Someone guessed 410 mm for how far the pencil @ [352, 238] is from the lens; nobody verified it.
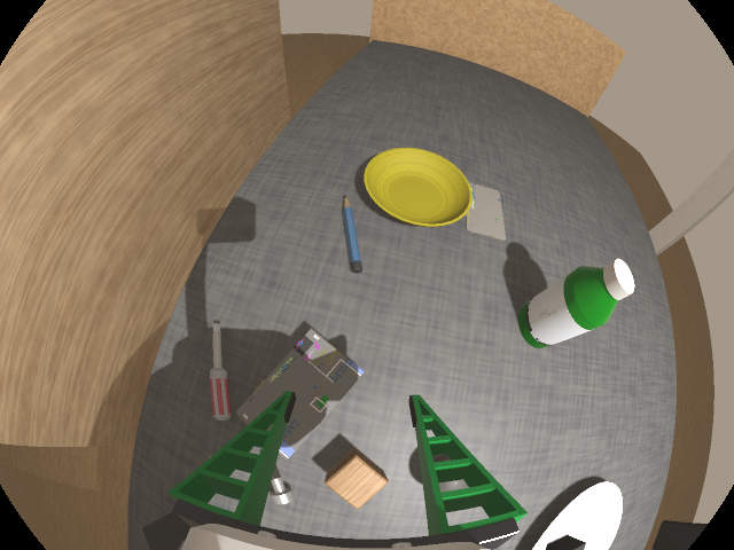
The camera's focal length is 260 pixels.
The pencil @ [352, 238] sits 261 mm from the camera.
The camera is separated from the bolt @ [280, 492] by 153 mm.
